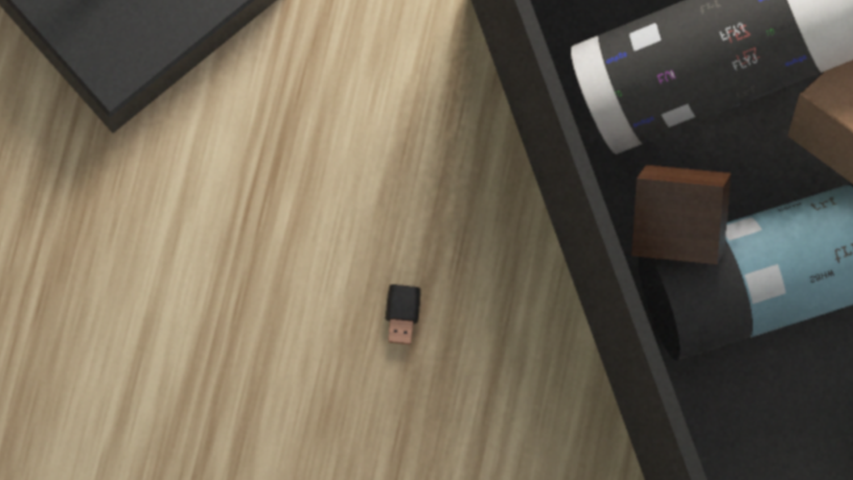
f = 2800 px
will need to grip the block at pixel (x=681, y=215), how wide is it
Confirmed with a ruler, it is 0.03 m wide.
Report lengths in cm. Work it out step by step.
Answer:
Real span ≈ 3.0 cm (given)
No estimate is needed, so the answer is 3.0 cm.
